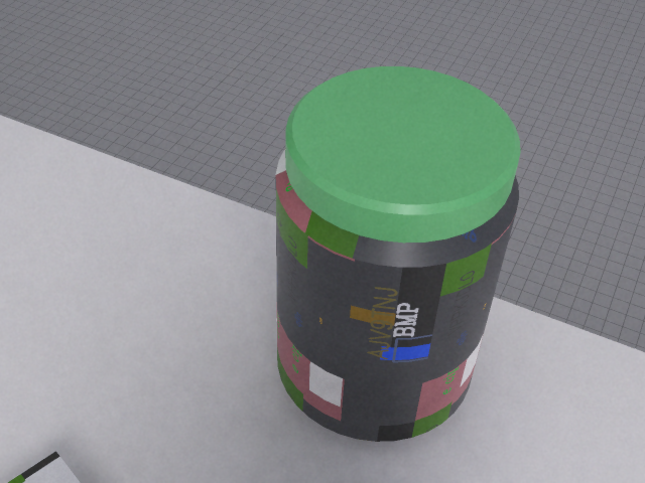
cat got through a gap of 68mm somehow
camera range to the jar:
248mm
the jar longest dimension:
134mm
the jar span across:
72mm
